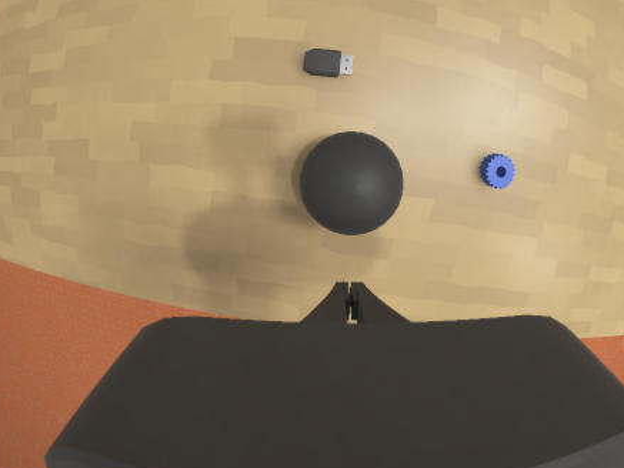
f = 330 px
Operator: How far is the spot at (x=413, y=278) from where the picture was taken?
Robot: 26.1 cm
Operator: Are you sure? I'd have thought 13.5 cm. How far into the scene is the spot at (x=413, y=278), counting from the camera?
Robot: 26.1 cm
